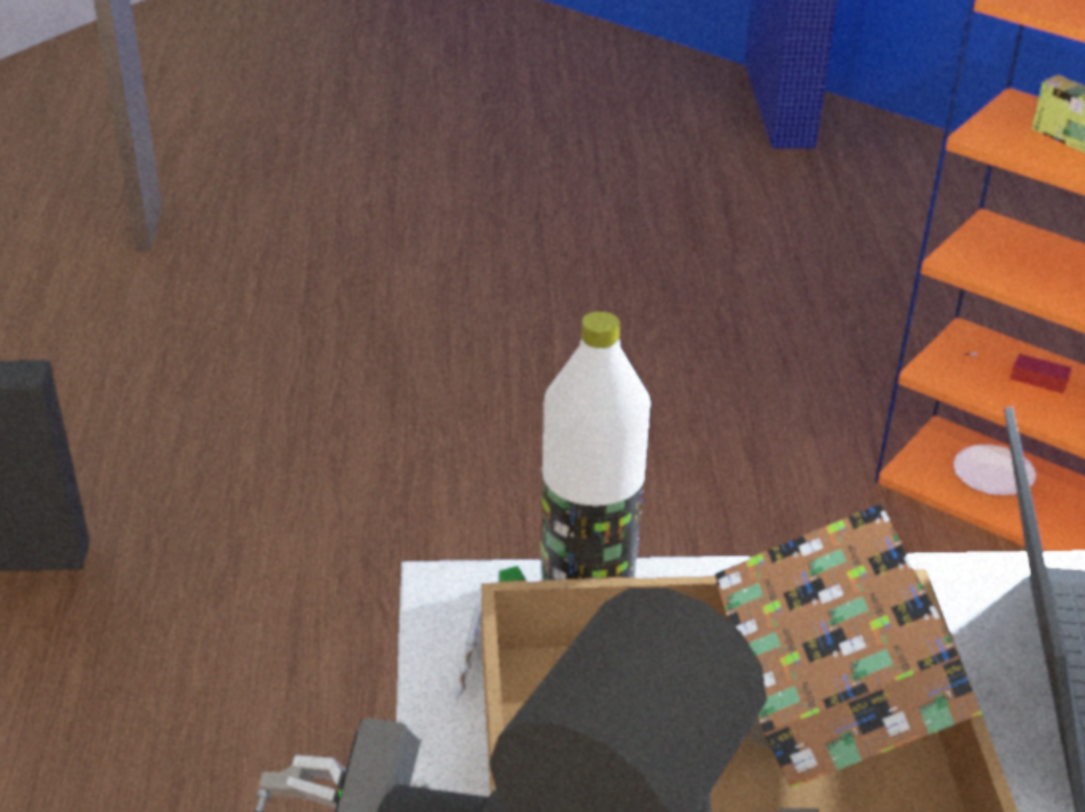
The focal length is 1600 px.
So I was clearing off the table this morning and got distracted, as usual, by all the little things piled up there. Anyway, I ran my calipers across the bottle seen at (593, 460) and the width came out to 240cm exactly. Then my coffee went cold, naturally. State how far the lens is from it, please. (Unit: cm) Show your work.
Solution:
240cm can't be right, so I'll go by the picture.
True size ≈ 8.4 cm
Edges: (543, 445), (643, 448)
Size in pixels = √((643 - 543)² + (448 - 445)²) = 100 px
Depth = focal length · true size / size in pixels = 1600 · 8.4 / 100 = 134.4 cm
